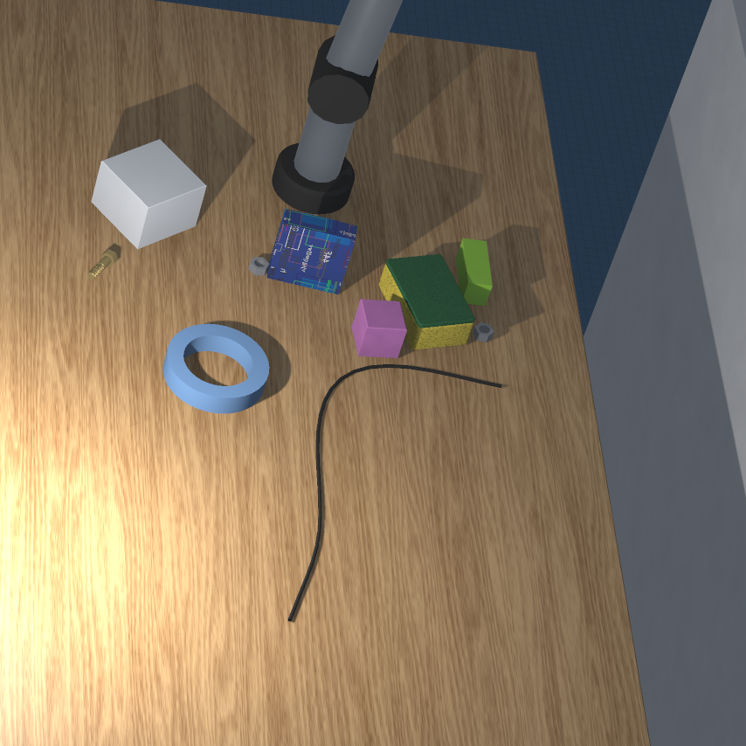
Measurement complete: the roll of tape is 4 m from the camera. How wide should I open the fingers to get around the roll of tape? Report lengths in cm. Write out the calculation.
Depth ≈ 400.0 cm (your figure)
Endpoints: (167, 352), (265, 385)
Size in the image = √((265 − 167)² + (385 − 352)²) = 103 px
Focal length ≈ 3740 px
Actual size = depth × size in the image / focal length = 400.0 × 103 / 3740 = 11.0 cm
